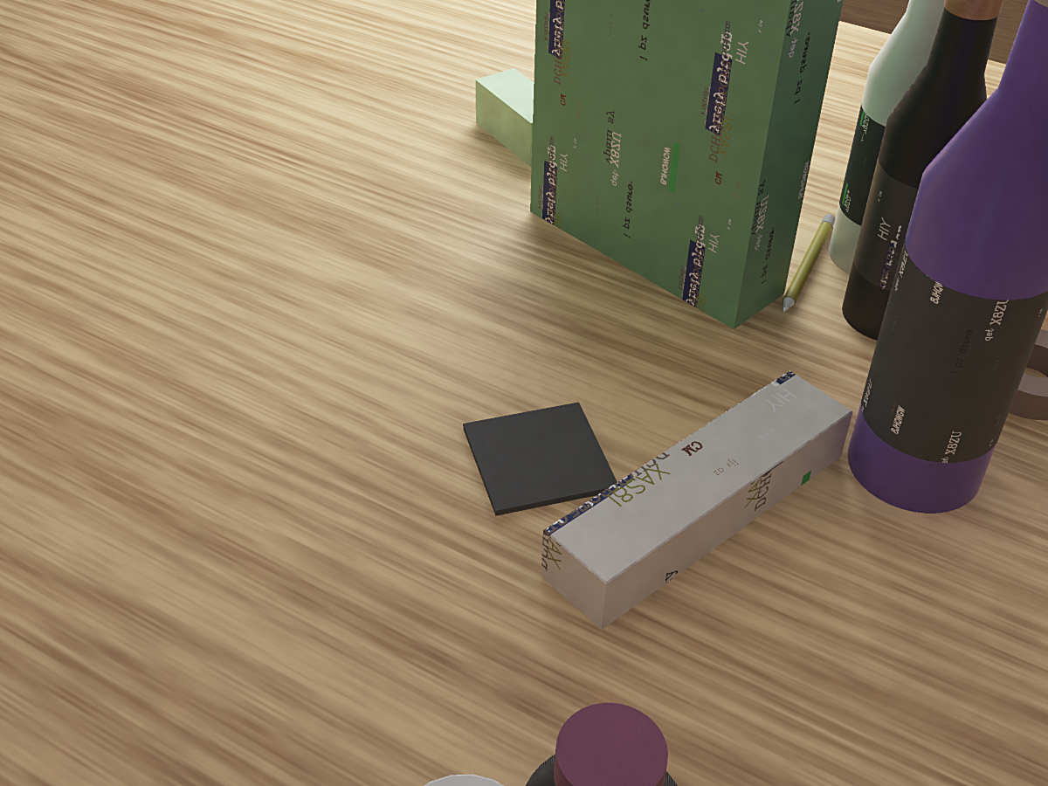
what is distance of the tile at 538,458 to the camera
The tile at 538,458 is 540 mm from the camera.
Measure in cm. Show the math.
Distance: about 54.0 cm (from the question)
Answer: 54.0 cm
